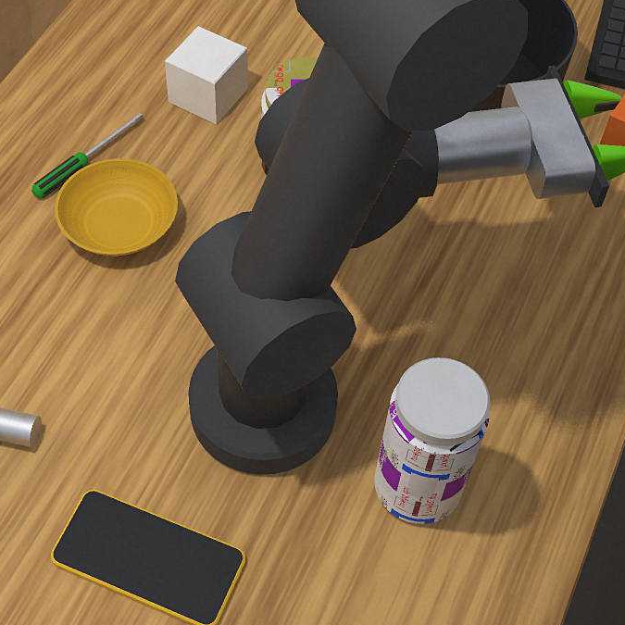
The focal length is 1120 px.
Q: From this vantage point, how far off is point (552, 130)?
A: 88.6 centimetres
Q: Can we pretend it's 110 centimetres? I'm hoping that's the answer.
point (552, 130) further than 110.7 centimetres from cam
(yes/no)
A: no
